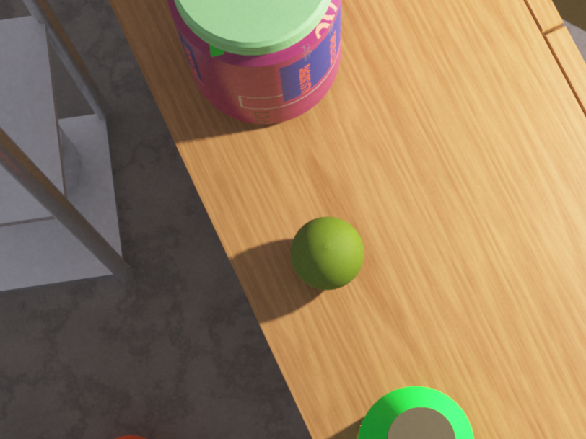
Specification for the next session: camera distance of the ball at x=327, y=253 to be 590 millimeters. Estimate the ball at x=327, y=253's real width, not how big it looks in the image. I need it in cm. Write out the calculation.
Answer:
Distance from the camera ≈ 69.6 cm
Edges: (292, 264), (361, 241)
Apparent size = sqrt((361 - 292)^2 + (264 - 241)^2) = 73 px
Focal length ≈ 1310 px
Physical size = distance from the camera * apparent size / focal length = 69.6 * 73 / 1310 = 3.9 cm
